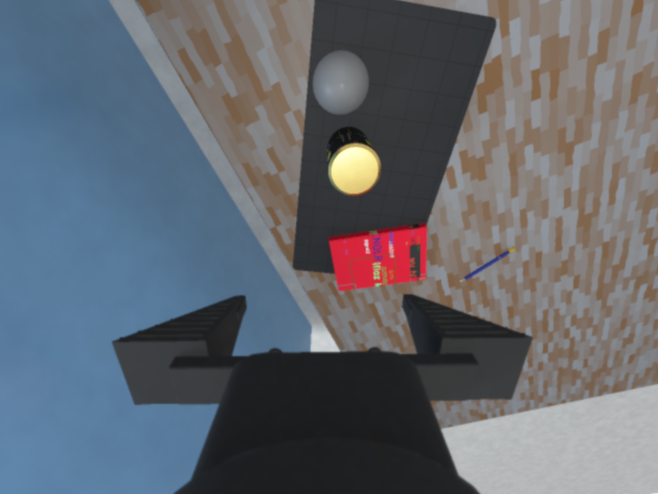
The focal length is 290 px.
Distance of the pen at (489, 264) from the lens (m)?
0.583 m or so.
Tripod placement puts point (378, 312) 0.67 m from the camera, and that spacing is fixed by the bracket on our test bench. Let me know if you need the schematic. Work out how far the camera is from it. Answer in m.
No need to estimate: it's 0.67 m.
